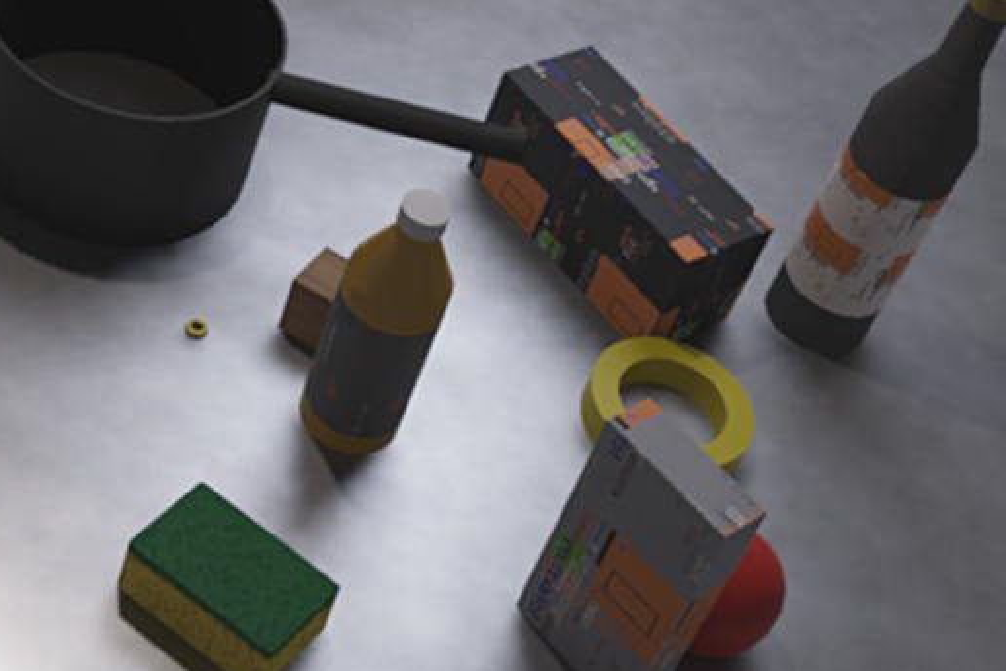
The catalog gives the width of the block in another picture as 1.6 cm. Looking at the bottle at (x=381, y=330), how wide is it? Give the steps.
Depth ~ 135.9 cm
Edges: (334, 301), (434, 339)
Size in the image = sqrt((434 - 334)**2 + (339 - 301)**2) = 107 px
Focal length ~ 2280 px
Real size = depth * size in the image / focal length = 135.9 * 107 / 2280 = 6.4 cm
